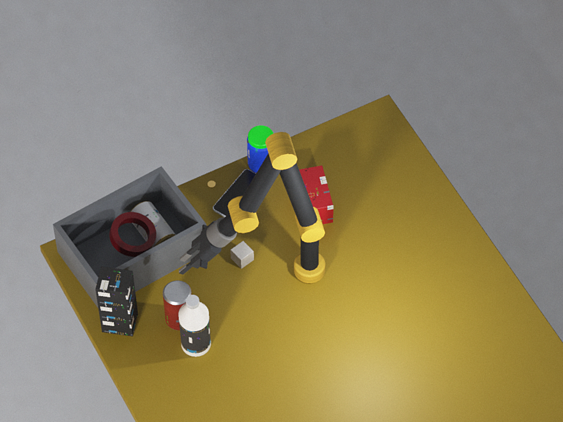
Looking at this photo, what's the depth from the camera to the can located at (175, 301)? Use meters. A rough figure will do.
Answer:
4.9 metres
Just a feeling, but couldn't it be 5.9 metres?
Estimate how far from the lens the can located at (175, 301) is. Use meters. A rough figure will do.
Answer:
4.9 metres
